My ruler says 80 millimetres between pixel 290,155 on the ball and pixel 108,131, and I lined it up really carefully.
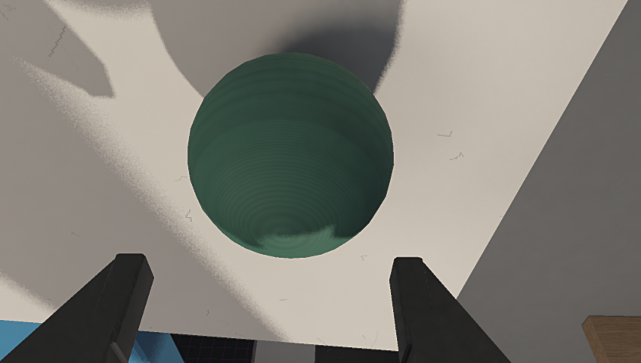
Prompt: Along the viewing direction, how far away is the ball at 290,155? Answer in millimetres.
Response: 86

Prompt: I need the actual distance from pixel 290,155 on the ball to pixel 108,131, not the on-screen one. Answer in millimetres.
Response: 80

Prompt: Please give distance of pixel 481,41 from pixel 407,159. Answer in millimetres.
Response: 42

